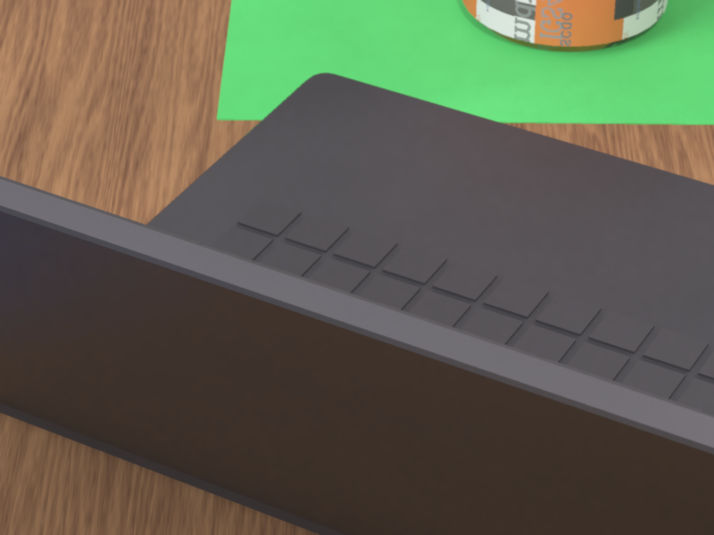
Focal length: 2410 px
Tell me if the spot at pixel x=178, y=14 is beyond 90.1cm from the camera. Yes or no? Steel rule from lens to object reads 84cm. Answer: No
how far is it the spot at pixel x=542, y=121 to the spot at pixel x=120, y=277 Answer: 32.3cm
